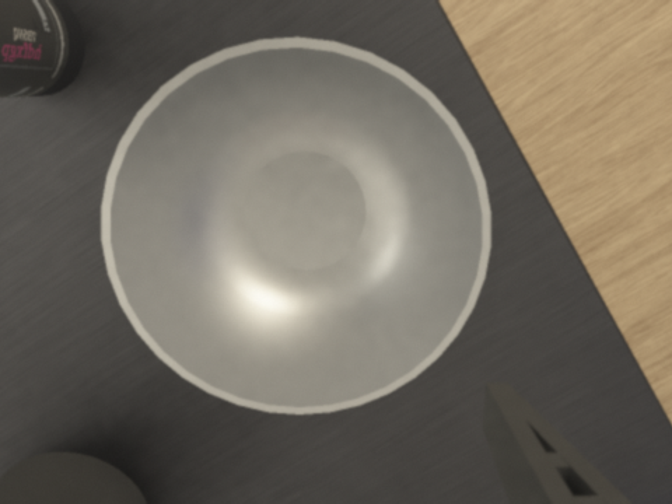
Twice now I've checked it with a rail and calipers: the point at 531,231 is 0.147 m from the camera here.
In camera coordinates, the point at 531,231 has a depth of 0.147 m.
